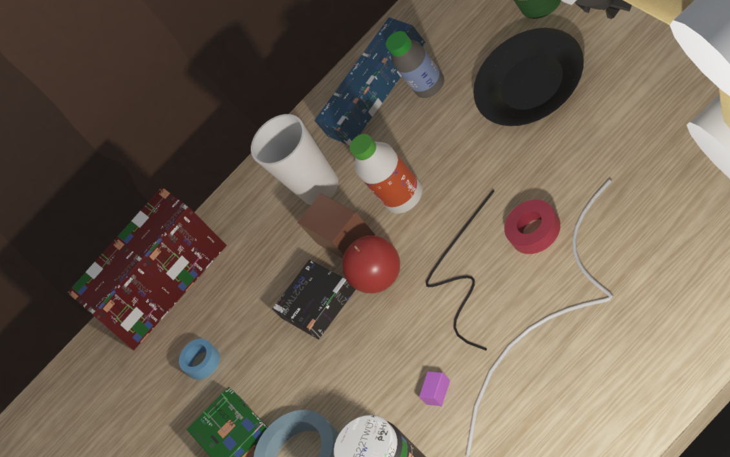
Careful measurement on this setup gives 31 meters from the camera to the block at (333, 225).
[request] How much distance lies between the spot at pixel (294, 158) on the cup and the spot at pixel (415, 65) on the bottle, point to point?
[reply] 0.2 meters
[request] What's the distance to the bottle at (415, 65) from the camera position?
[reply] 2.48 meters
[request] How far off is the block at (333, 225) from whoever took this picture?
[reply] It looks closer to 2.41 meters, so I'd double-check that 31 meters.
